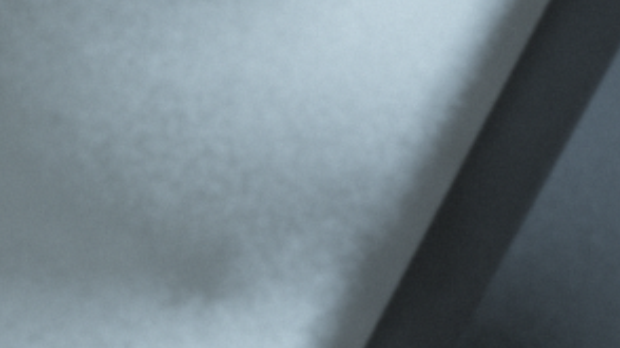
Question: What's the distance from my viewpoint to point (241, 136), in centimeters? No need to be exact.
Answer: 16

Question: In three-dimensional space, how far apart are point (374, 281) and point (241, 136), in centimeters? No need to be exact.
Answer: 4

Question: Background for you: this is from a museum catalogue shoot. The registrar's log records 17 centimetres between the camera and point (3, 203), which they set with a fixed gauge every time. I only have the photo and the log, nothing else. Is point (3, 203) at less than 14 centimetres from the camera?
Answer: no

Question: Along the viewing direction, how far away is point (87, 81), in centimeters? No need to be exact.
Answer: 16

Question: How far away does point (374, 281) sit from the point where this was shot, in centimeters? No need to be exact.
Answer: 17

